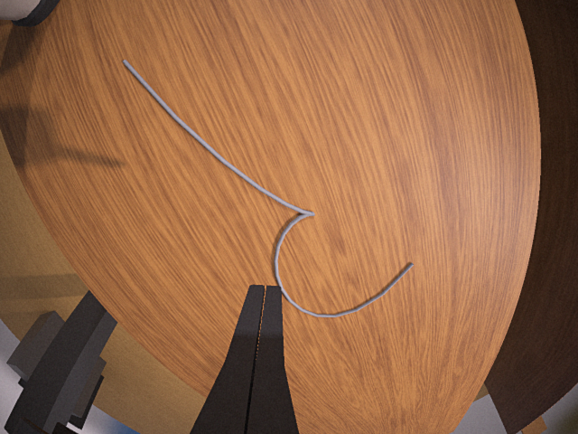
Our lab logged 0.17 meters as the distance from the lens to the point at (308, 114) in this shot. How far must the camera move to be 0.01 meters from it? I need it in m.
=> 0.16
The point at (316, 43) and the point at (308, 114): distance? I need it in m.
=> 0.052
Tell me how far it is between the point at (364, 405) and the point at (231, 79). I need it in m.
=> 0.54
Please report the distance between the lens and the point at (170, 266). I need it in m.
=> 0.227
